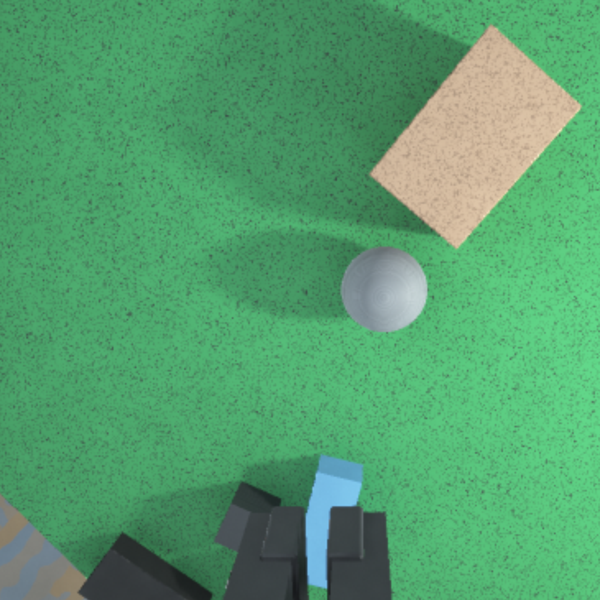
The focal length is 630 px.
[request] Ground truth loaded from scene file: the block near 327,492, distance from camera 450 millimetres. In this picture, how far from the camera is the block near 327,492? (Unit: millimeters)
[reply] The depth is 450 millimetres.
